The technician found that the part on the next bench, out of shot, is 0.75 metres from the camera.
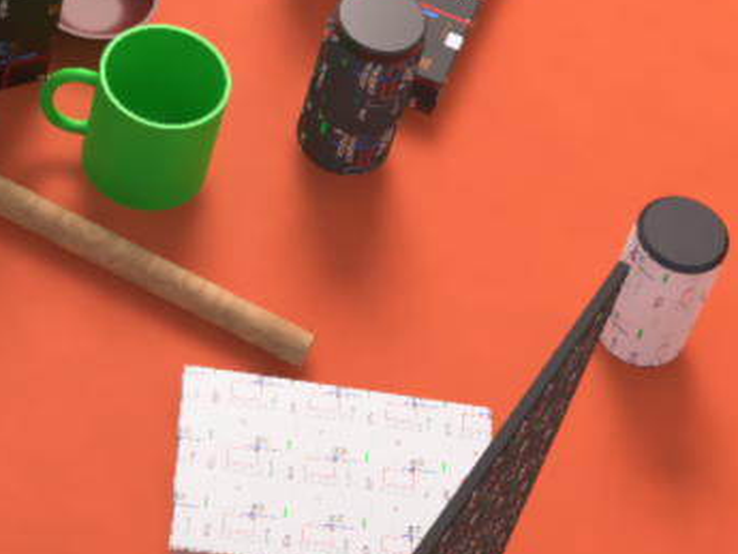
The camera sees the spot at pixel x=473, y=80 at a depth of 2.79 metres.
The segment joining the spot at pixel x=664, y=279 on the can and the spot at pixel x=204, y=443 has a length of 0.33 metres.
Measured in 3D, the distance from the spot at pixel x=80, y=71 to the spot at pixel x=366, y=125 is 0.21 metres.
